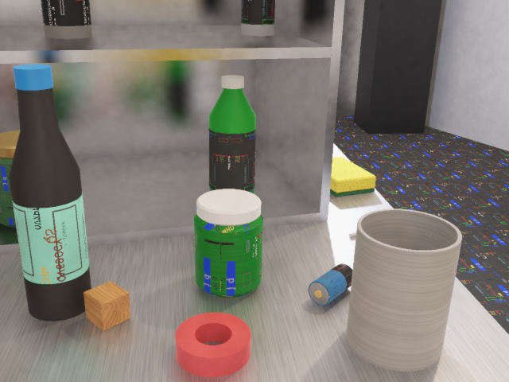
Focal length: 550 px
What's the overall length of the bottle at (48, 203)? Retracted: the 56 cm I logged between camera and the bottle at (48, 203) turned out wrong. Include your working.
Depth ≈ 48.6 cm
Endpoints: (28, 64), (65, 319)
Span in the image = √((65 − 28)² + (319 − 64)²) = 258 px
True span = depth × span in the image ÷ focal length = 48.6 × 258 ÷ 550 = 22.8 cm
